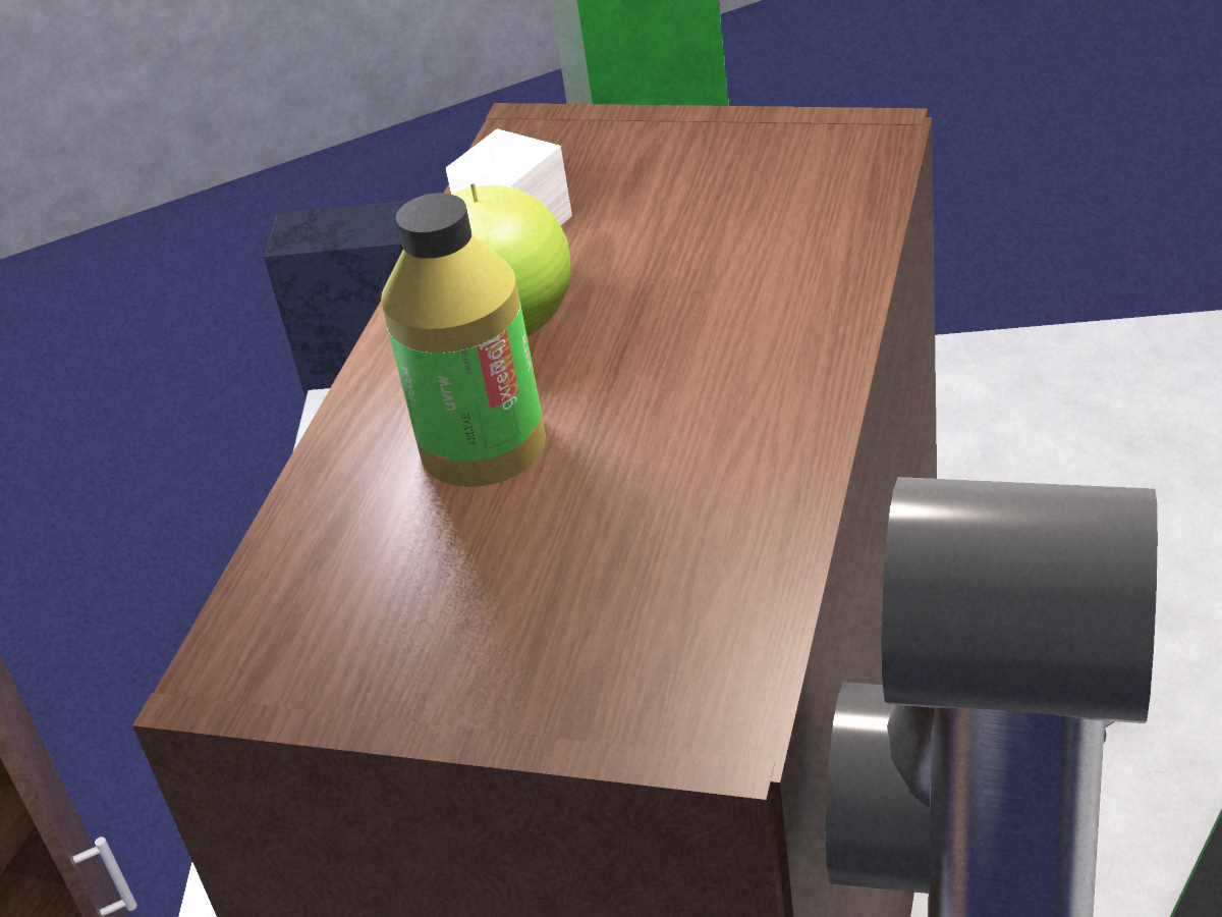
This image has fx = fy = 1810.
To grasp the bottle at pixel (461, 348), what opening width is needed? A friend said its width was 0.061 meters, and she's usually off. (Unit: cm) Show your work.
Depth: about 77.9 cm
Edge pixels: (394, 352), (525, 326)
Size in the image = sqrt((525 - 394)^2 + (352 - 326)^2) = 134 px
Physical size = depth * size in the image / focal length = 77.9 * 134 / 1810 = 5.8 cm
